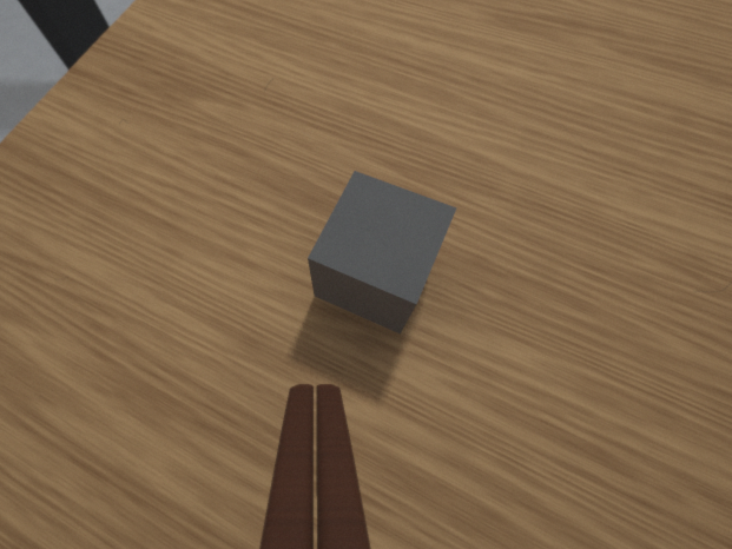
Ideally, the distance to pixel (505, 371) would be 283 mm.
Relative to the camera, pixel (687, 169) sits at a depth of 237 mm.
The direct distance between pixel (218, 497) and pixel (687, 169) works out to 278 mm.
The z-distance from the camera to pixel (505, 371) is 190 mm.
